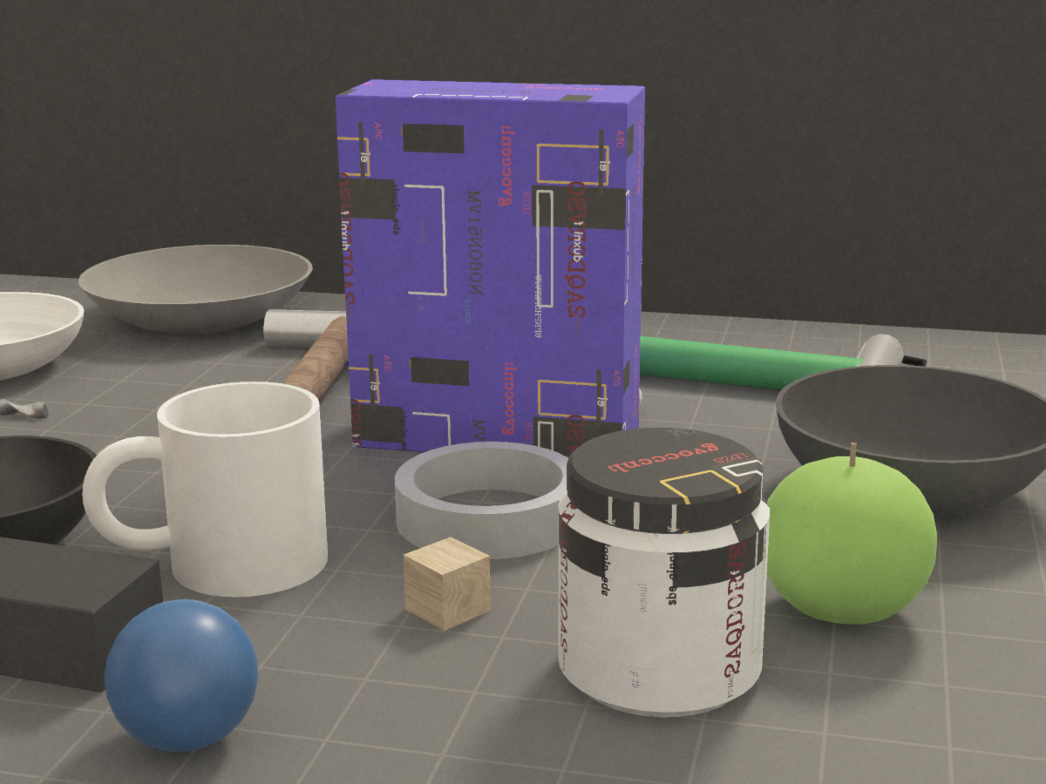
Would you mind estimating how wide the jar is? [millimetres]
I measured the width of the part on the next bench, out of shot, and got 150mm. 82
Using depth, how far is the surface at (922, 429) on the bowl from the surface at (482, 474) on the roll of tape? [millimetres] 249
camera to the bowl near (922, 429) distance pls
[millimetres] 843
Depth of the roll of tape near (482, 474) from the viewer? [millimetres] 805
